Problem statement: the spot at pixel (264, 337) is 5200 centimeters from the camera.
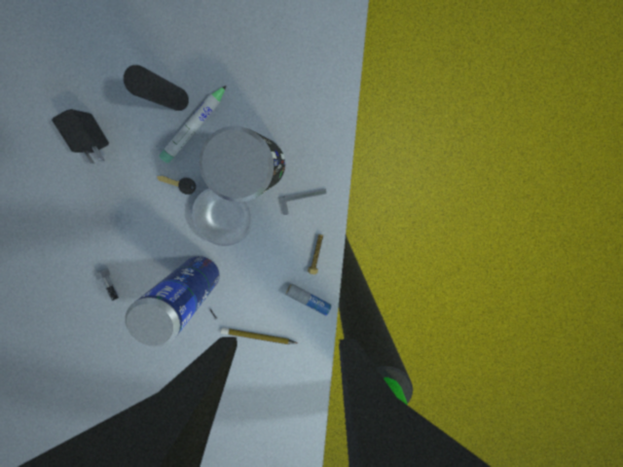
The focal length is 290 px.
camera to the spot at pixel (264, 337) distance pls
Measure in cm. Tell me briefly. About 42.3 centimeters, going by the photo. Is 5200 centimeters a typo?
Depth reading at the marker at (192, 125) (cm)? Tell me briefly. I'd estimate 34.6 centimeters.
